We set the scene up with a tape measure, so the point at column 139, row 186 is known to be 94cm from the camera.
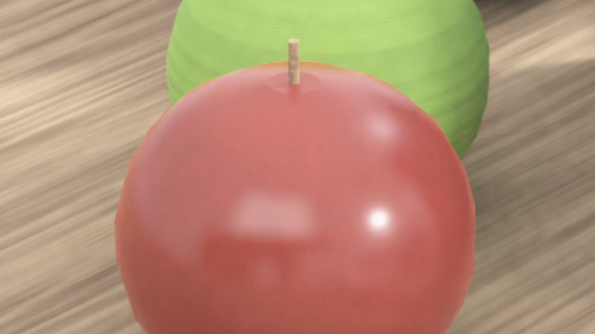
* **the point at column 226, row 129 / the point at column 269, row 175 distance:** 2.3cm
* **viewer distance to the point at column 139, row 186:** 94cm
